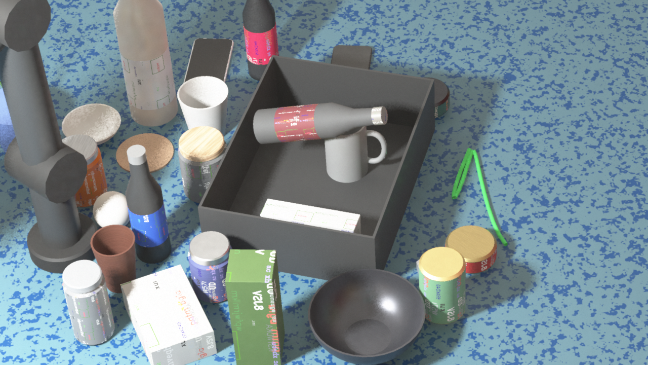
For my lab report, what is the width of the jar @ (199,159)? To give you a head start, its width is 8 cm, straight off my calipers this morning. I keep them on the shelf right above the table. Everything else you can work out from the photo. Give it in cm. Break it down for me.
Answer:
Actual size: about 8.0 cm, as given
Answer: 8.0 cm
